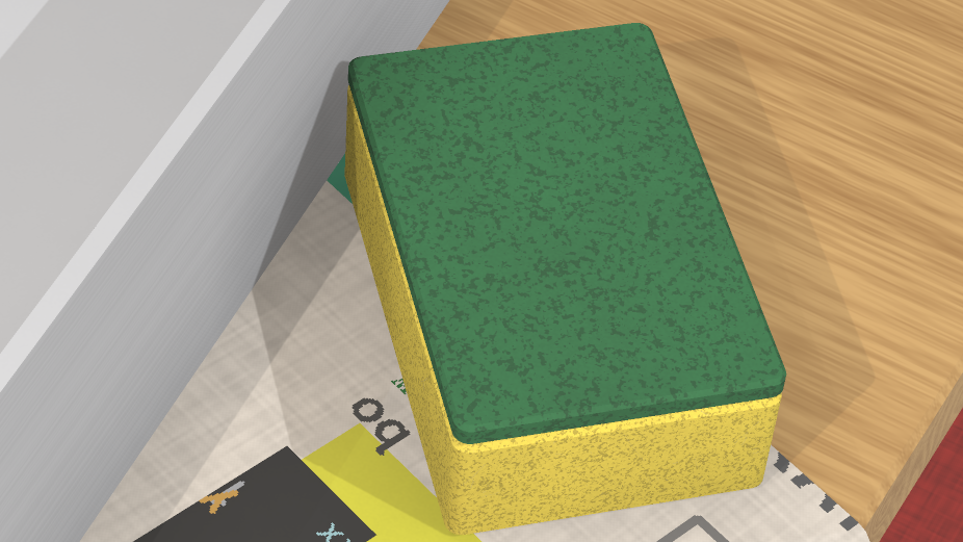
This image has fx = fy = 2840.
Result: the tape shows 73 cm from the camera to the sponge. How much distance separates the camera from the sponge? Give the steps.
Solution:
Depth ≈ 73.0 cm (as stated)
So the depth is 73.0 cm.
